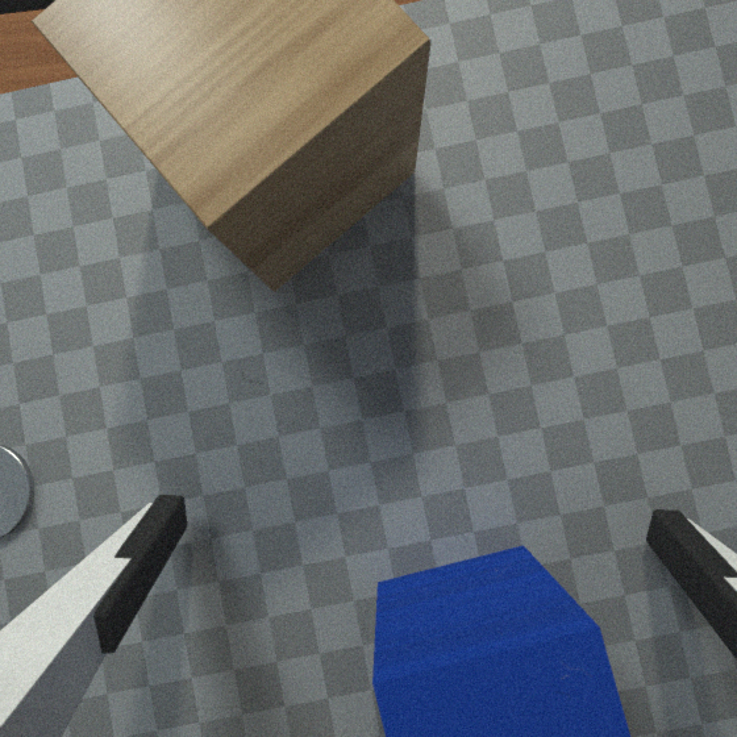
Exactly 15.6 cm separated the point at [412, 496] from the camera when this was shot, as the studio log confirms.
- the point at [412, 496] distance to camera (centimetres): 15.6
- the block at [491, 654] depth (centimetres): 9.9
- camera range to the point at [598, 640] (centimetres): 9.9
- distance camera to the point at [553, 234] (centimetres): 15.9
